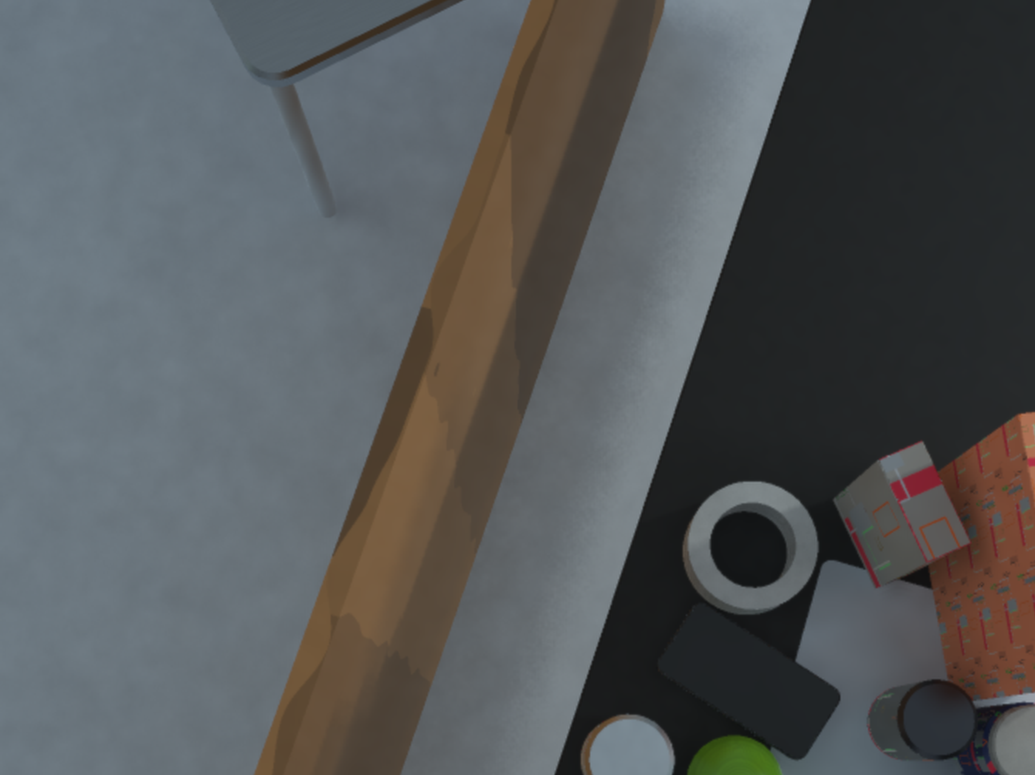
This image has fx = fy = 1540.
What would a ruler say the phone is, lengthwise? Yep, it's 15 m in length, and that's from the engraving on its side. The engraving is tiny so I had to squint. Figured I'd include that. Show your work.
15 m can't be right, so I'll go by the picture.
Depth ≈ 137.2 cm
Opposite edges: (676, 634), (822, 729)
Apparent span = √((822 - 676)² + (729 - 634)²) = 174 px
Real span = depth × apparent span / focal length = 137.2 × 174 / 1540 = 15.5 cm
